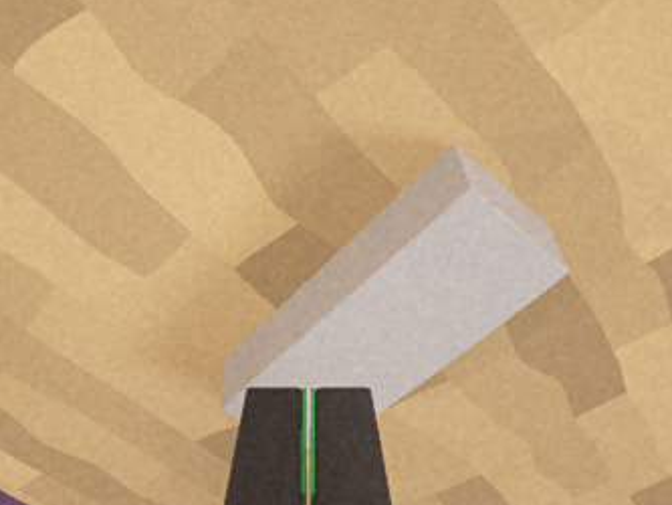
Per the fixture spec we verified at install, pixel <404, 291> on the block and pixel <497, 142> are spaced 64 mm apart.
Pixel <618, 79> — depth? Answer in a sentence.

That's 212 mm.

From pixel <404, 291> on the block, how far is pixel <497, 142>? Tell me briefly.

64 mm

